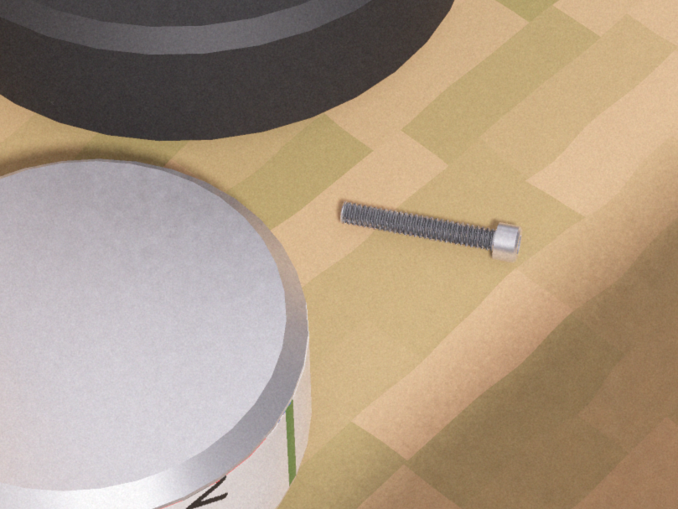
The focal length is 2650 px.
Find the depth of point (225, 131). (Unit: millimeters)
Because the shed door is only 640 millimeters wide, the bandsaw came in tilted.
562
